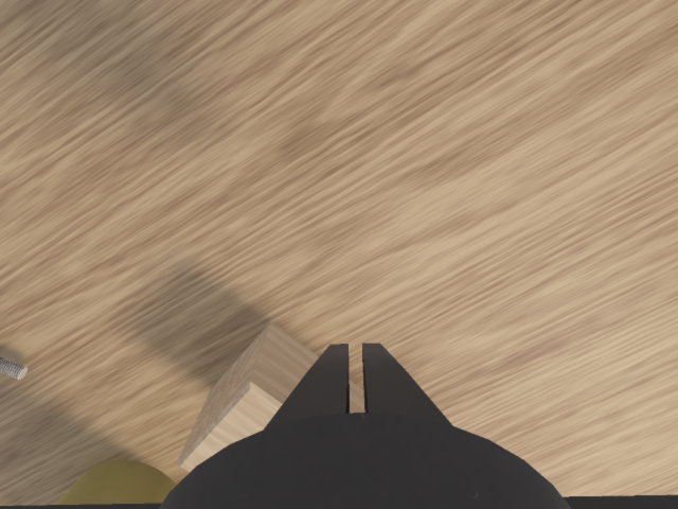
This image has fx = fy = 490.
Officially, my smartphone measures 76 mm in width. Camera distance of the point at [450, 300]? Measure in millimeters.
205 mm.

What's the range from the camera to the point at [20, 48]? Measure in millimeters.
178 mm.

